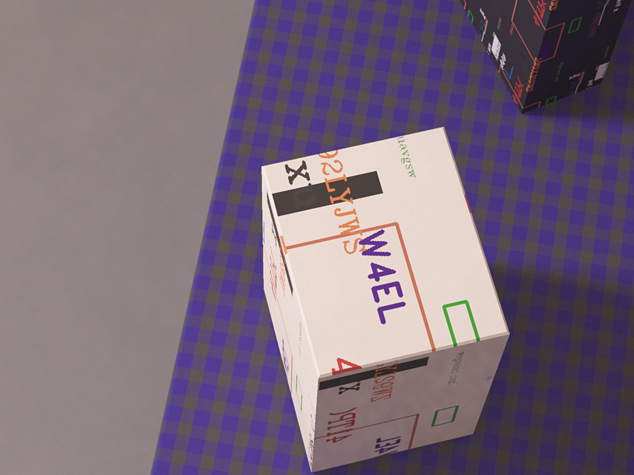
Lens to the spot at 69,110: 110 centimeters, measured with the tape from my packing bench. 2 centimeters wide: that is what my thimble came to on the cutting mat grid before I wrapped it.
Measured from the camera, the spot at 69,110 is 110 centimeters away.
